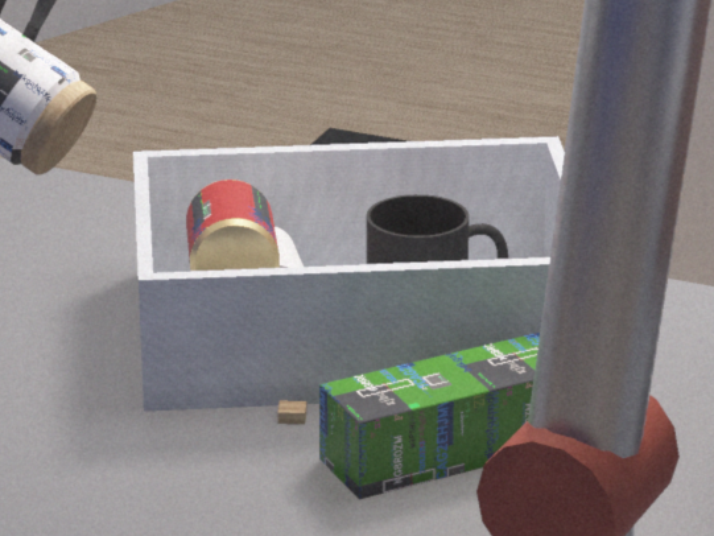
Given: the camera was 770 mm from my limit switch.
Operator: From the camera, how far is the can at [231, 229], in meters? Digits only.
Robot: 2.27
